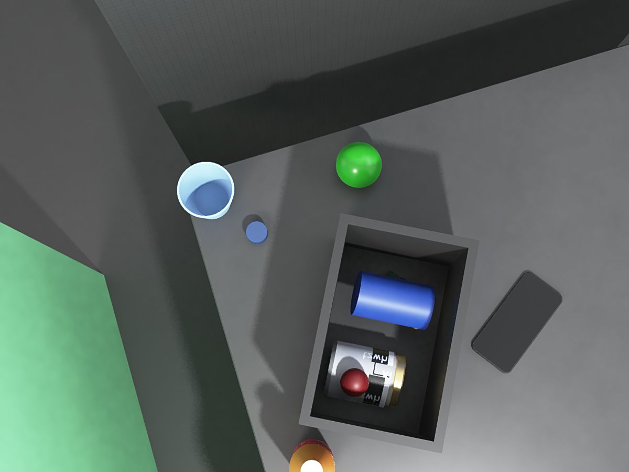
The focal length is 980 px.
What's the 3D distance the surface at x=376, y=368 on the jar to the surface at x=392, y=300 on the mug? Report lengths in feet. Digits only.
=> 0.4
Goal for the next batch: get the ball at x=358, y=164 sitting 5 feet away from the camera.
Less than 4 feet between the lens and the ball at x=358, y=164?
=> no
